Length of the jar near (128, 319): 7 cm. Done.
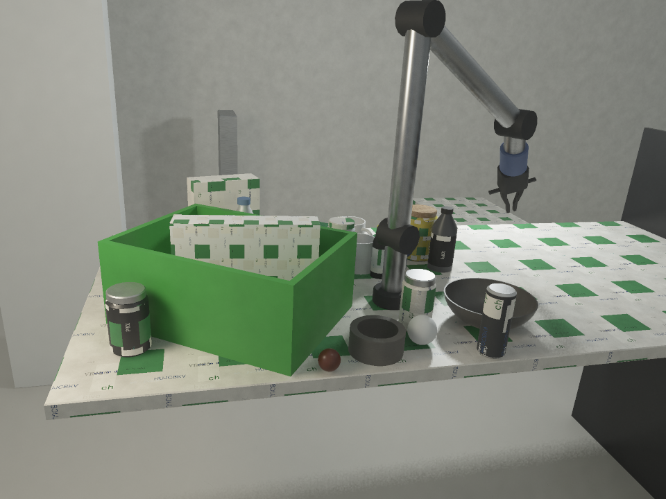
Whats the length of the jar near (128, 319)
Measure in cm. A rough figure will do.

7 cm.

